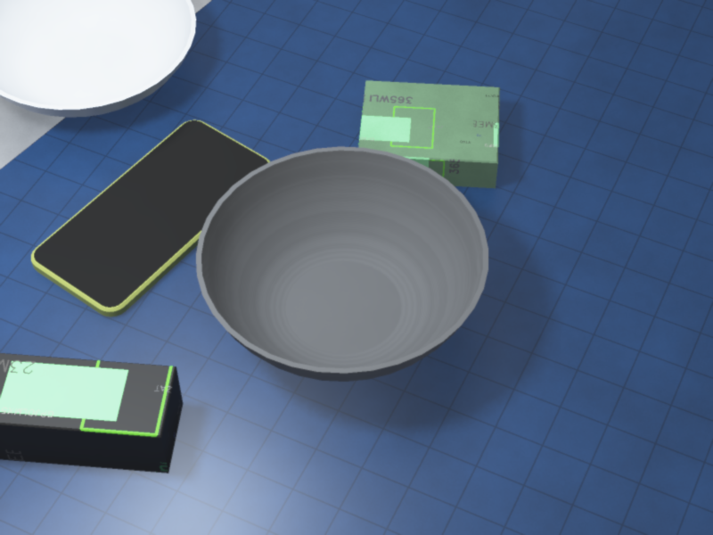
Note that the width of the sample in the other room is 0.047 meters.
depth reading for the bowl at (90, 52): 0.98 meters
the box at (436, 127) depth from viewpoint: 0.904 meters
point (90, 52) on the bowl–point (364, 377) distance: 0.355 meters
